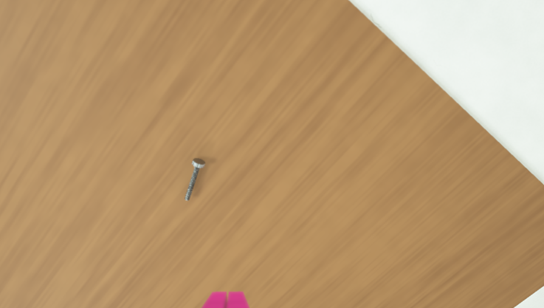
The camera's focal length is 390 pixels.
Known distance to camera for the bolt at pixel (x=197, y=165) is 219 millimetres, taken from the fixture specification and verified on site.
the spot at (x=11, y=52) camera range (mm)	195
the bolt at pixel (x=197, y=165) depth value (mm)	219
